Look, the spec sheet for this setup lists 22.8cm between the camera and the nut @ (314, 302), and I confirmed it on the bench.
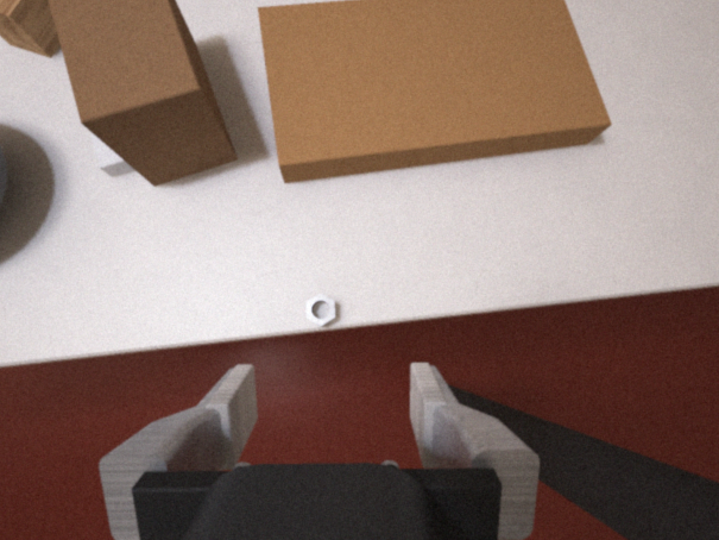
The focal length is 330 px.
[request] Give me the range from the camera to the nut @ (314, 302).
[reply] 22.8cm.
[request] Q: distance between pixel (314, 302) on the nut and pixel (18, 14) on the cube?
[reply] 29.9cm.
